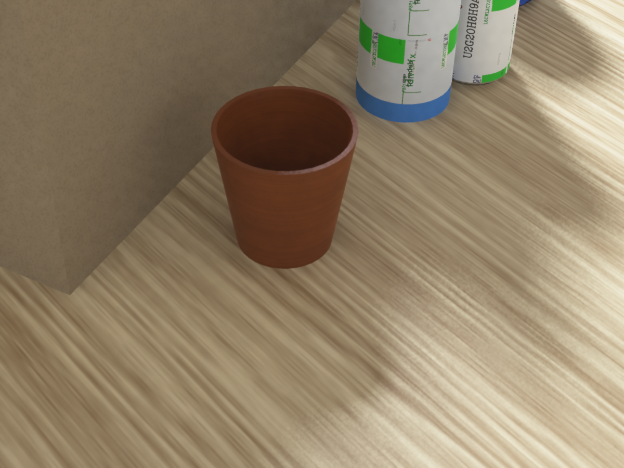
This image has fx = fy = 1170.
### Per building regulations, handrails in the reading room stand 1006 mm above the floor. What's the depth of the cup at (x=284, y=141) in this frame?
The depth of the cup at (x=284, y=141) is 689 mm.

